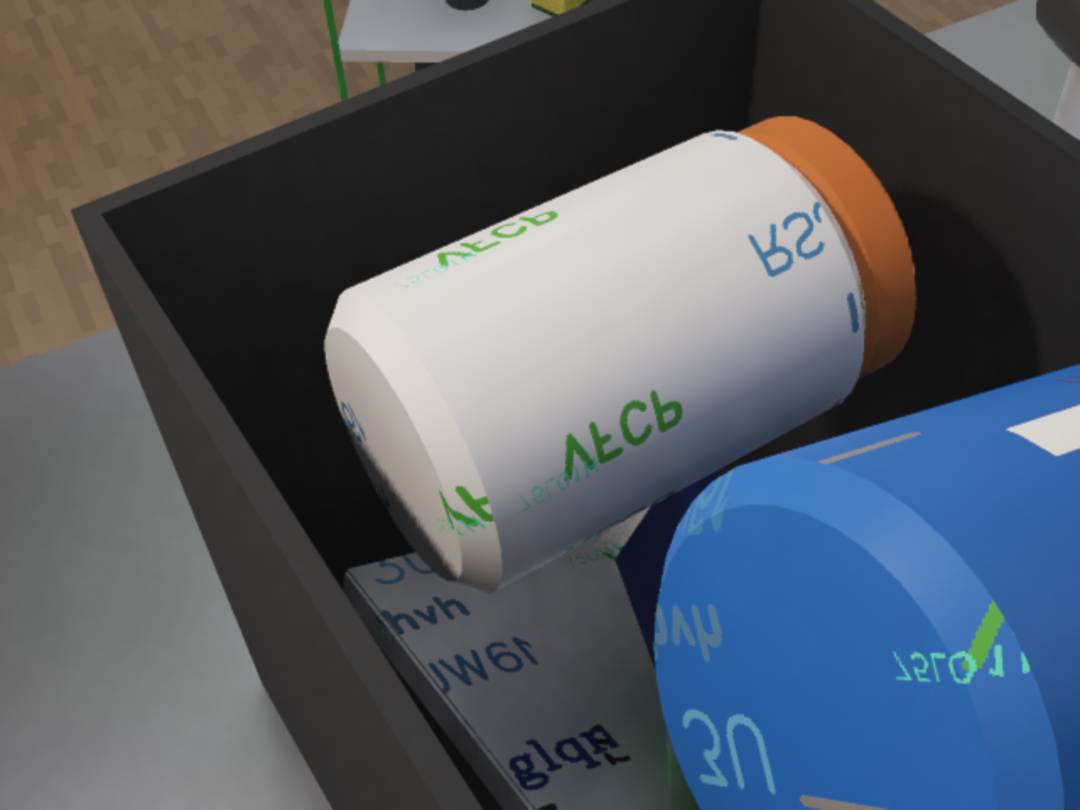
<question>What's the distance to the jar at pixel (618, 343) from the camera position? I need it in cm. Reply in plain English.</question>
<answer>It's 26.6 centimeters away.</answer>
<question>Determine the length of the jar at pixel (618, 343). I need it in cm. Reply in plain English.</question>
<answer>Estimated 13.3 centimeters.</answer>
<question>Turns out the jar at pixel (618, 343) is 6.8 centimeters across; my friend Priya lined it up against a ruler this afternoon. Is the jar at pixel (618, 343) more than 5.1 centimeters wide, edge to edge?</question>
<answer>Yep</answer>
